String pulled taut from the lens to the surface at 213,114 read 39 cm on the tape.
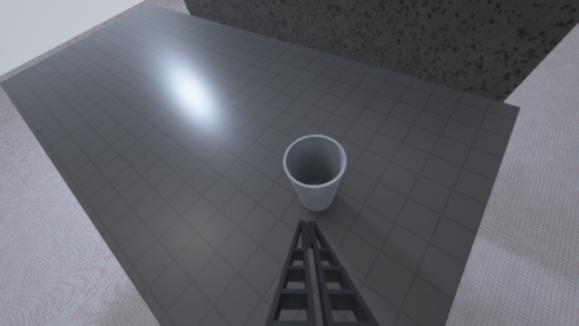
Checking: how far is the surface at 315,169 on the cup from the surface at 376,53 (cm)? 42.6 cm
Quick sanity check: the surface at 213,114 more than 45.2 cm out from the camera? no
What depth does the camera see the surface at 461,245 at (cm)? 22.3 cm
